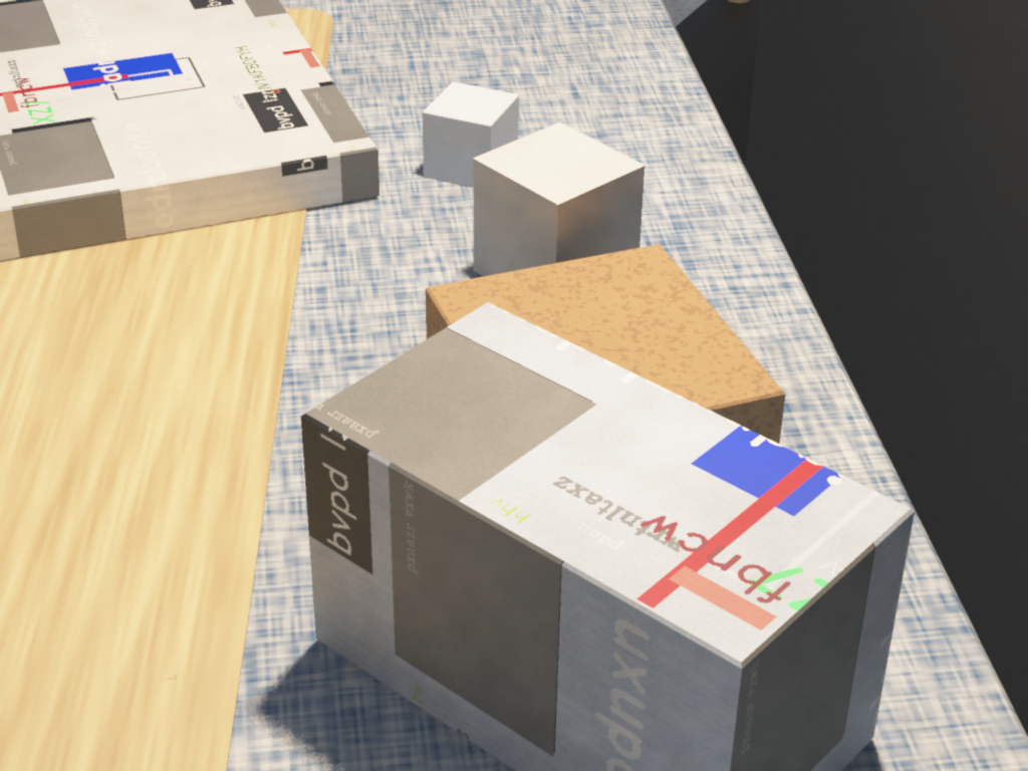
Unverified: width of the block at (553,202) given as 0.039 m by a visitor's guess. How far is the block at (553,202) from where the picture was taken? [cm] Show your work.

Real size: about 5.8 cm
Endpoints: (473, 208), (644, 177)
Apparent size = sqrt((644 - 473)^2 + (208 - 177)^2) = 174 px
Focal length: about 1820 px
Distance from the camera = focal length * real size / apparent size = 1820 * 5.8 / 174 = 60.7 cm
